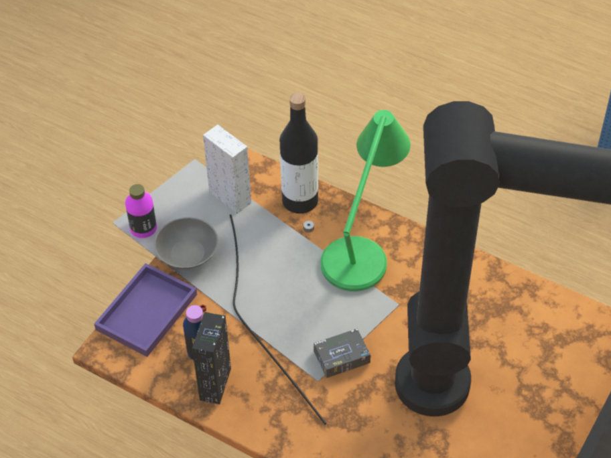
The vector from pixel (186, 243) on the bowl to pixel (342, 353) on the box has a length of 0.4 m.
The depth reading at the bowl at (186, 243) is 2.6 m.
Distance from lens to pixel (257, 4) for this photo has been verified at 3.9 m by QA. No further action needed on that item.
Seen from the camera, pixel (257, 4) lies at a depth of 3.9 m.
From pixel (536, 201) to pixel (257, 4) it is 1.1 m.
